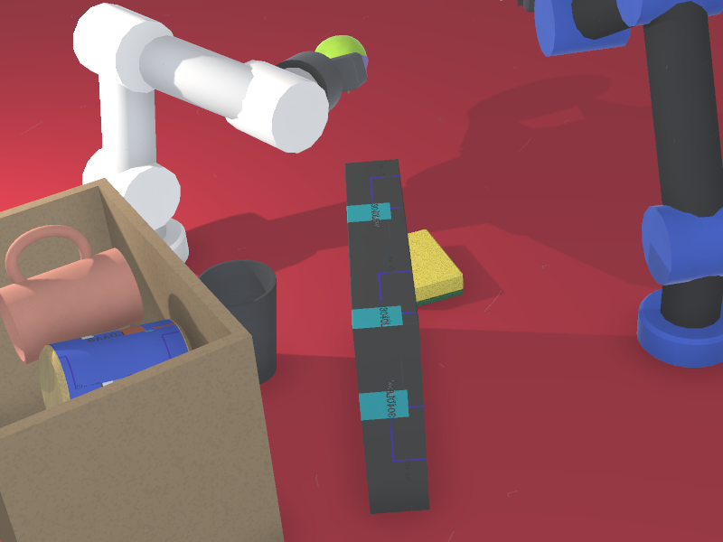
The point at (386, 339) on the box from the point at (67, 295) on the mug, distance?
Roughly 0.26 meters

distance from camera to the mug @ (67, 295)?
Roughly 0.932 meters

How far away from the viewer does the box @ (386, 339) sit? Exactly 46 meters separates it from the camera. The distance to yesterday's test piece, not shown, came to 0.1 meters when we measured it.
That 46 meters doesn't fit this picture. I'd estimate 0.891 meters.

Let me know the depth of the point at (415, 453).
Roughly 0.958 meters

